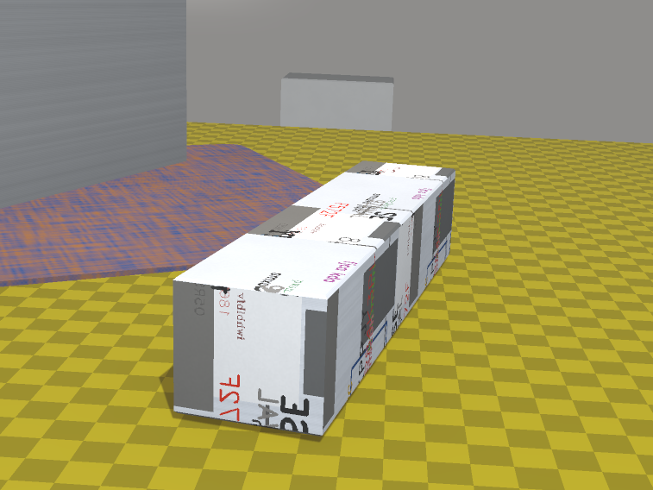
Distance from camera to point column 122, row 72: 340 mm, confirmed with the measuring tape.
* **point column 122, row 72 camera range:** 340 mm
